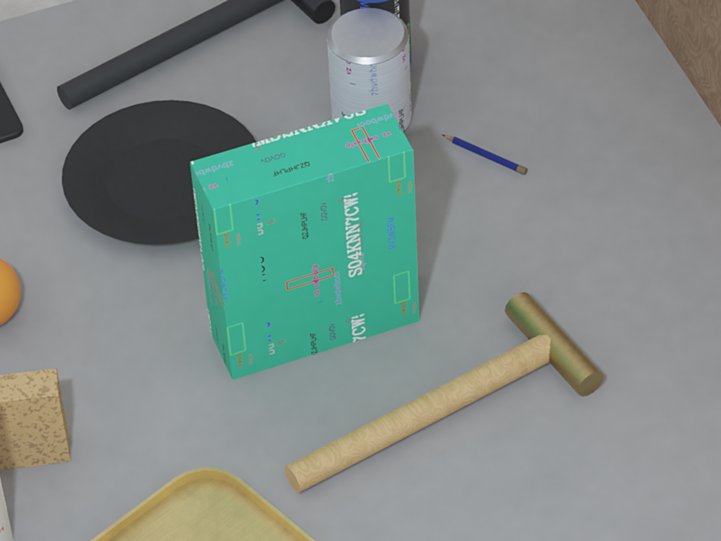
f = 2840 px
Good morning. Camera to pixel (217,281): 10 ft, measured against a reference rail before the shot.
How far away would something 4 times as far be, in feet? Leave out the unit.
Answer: 40
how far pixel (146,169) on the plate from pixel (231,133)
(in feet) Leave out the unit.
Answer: 0.4
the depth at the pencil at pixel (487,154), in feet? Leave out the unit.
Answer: 11
